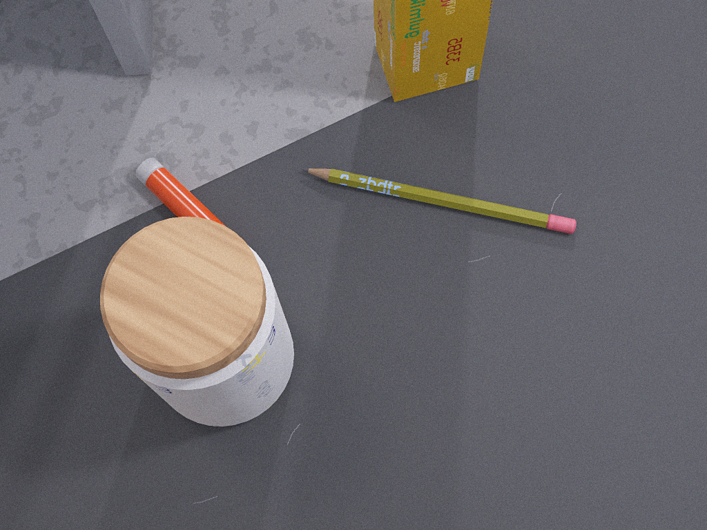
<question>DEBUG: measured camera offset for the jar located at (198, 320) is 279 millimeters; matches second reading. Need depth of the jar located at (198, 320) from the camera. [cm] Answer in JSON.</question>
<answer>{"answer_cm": 27.9}</answer>
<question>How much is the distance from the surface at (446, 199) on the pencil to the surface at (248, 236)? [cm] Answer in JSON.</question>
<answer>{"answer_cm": 7.9}</answer>
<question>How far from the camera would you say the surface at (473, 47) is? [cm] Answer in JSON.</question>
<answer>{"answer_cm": 37.2}</answer>
